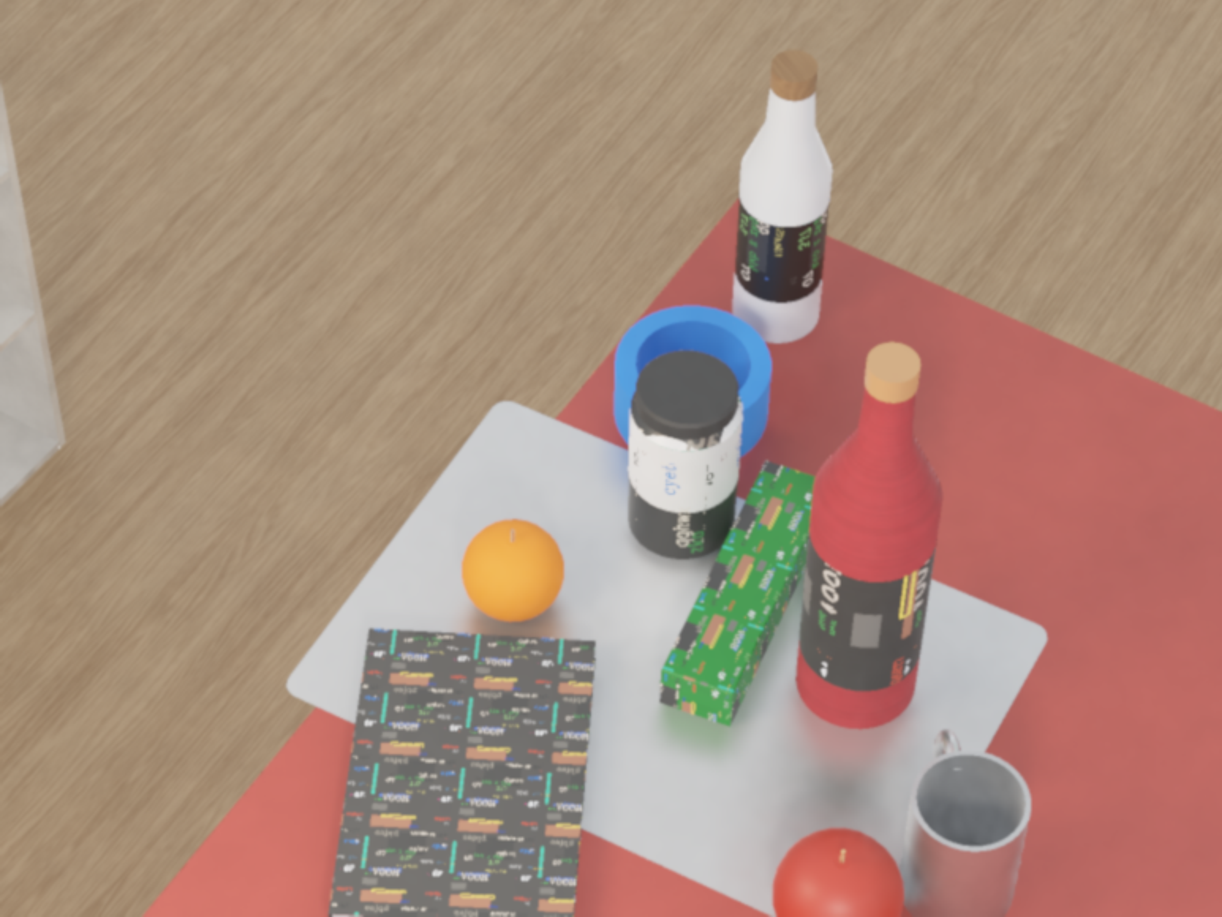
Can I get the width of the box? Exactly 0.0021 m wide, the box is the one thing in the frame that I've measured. It looks closer to 0.05 m, so I'd double-check that 0.0021 m.
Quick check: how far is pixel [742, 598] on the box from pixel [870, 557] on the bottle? roughly 0.17 m
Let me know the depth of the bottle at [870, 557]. Maybe 1.87 m.
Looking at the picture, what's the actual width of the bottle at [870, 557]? About 0.07 m across.
